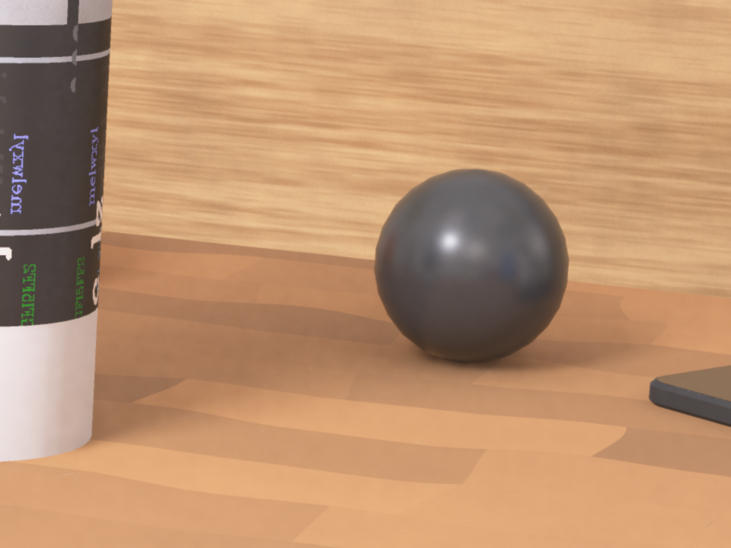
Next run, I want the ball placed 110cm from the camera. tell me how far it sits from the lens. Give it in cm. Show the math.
Actual size ≈ 6.6 cm
Edge pixels: (375, 266), (568, 266)
Apparent size = 568 - 375 = 193 px
Focal length ≈ 3150 px
Depth = focal length · actual size / apparent size = 3150 · 6.6 / 193 = 107.7 cm
